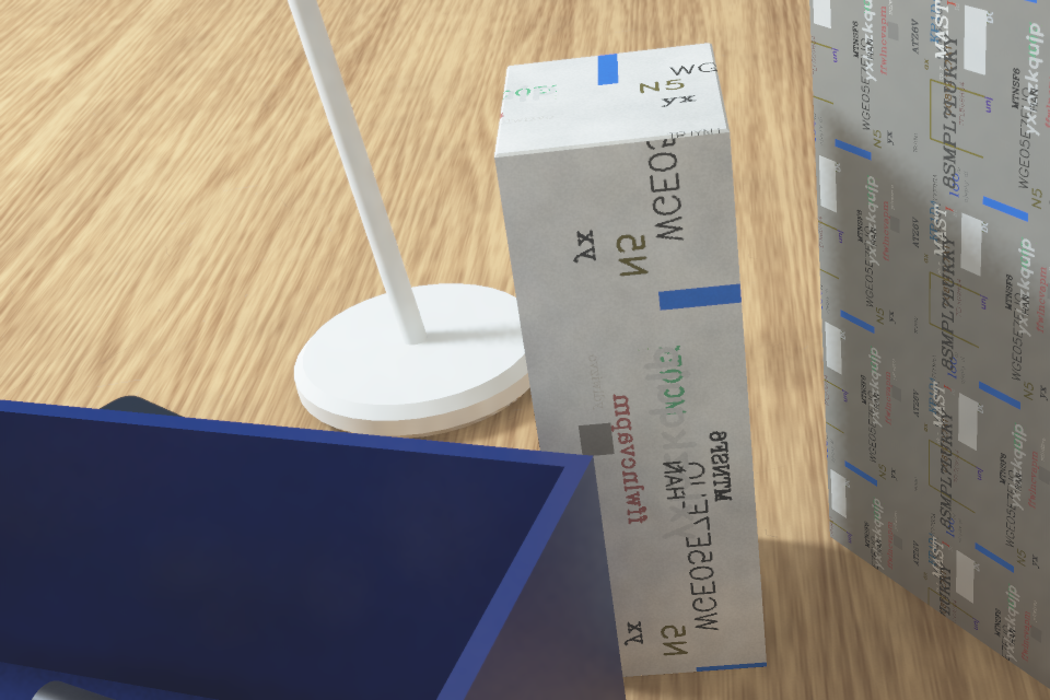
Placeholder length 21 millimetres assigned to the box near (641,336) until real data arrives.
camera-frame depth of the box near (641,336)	442 millimetres
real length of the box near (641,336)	208 millimetres
